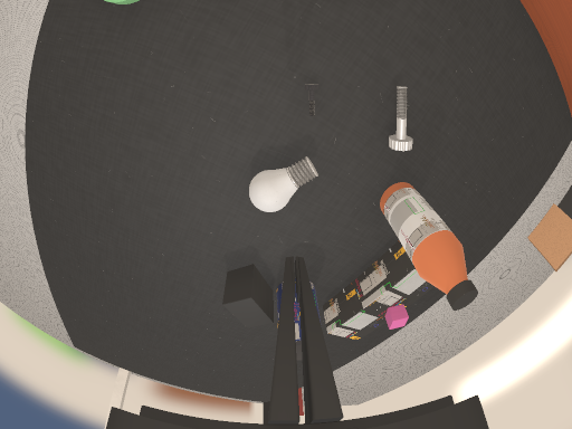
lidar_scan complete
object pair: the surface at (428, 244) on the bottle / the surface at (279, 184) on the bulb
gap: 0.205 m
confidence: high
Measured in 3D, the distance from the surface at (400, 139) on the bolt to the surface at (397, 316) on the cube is 0.339 m.
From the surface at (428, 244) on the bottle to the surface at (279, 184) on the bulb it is 0.205 m.
